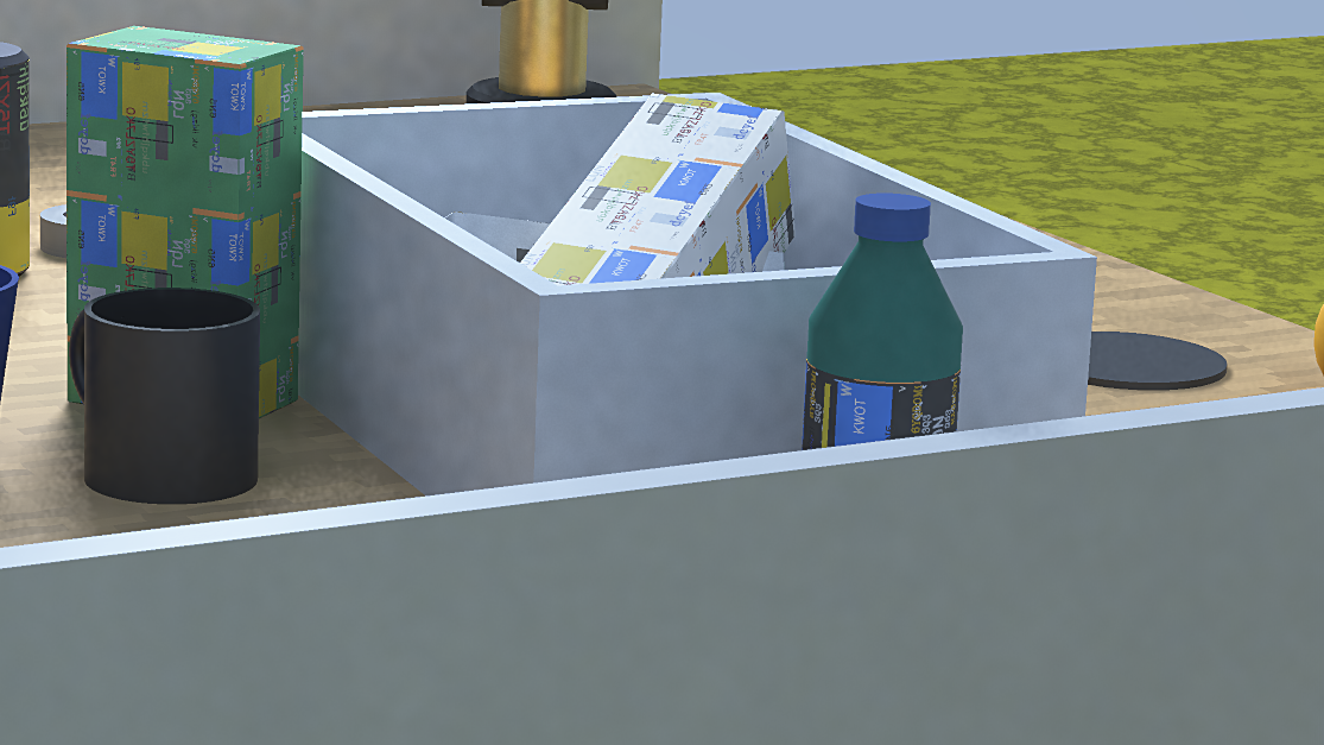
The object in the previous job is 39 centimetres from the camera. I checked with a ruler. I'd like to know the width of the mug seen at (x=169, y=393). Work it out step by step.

Distance from the camera ≈ 160.6 cm
Endpoints: (80, 396), (258, 396)
Size in the image = 258 - 80 = 178 px
Focal length ≈ 3680 px
True size = distance from the camera · size in the image / focal length = 160.6 · 178 / 3680 = 7.8 cm
